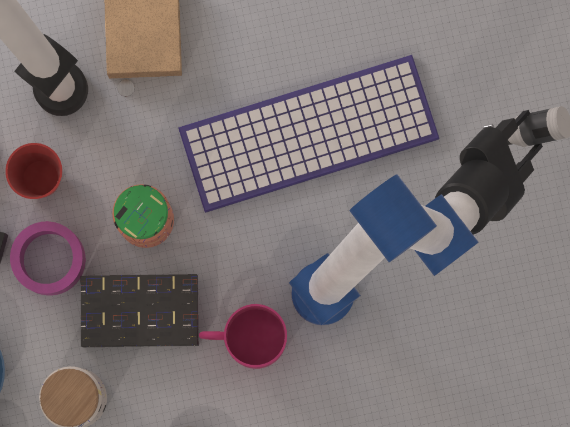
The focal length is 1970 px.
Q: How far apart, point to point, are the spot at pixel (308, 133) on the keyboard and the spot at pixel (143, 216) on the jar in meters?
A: 0.29 m.
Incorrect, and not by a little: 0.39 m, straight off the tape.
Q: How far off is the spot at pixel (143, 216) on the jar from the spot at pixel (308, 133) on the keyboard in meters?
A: 0.39 m.
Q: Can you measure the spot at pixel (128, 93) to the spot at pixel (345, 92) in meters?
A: 0.43 m.
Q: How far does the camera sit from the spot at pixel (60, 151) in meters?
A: 3.89 m.
